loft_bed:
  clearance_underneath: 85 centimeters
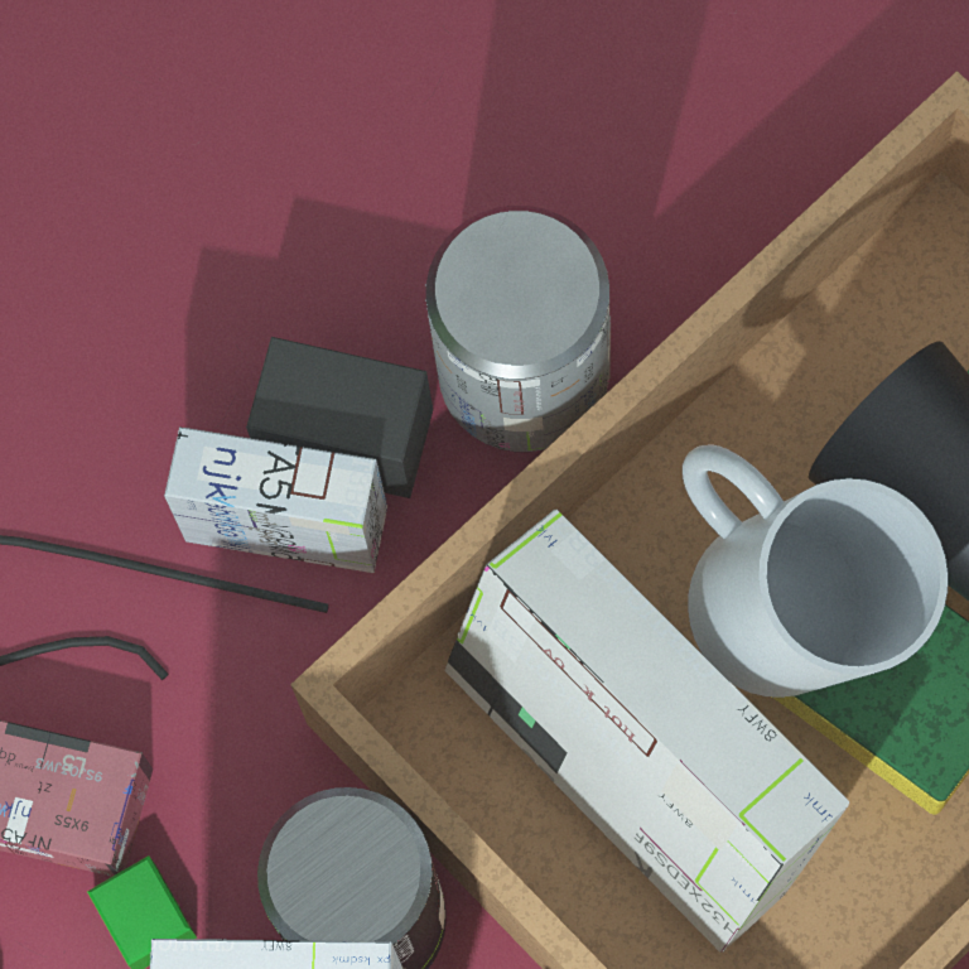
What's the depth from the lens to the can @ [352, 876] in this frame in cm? The can @ [352, 876] sits about 127 centimeters away.
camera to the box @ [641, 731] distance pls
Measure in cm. Approximately 130 centimeters.
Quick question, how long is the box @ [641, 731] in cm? Somewhere around 17 centimeters.
